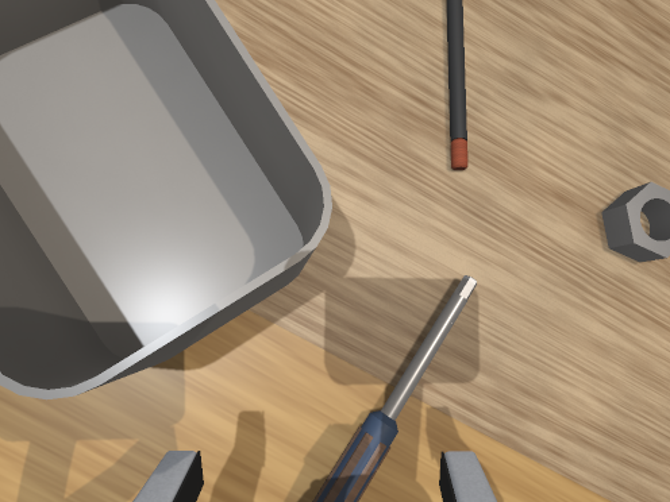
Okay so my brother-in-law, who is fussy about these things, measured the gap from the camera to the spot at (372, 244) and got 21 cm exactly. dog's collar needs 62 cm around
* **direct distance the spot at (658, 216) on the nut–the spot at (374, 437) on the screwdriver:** 17.4 cm
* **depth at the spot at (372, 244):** 21 cm
